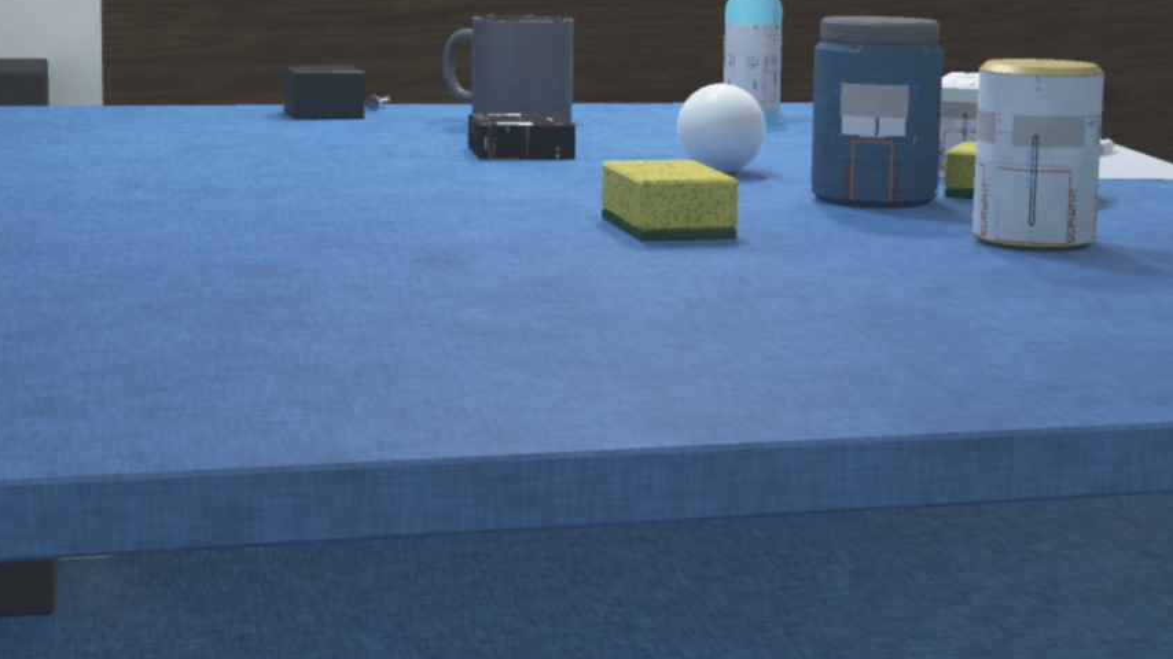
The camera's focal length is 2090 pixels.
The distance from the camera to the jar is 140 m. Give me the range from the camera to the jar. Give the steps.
140 m can't be right, so I'll go by the picture.
Real span: about 12.8 cm
Edge pixels: (873, 208), (880, 17)
Span in pixels = sqrt((880 - 873)^2 + (208 - 17)^2) = 191 px
Distance = focal length * real span / span in pixels = 2090 * 12.8 / 191 = 140.1 cm
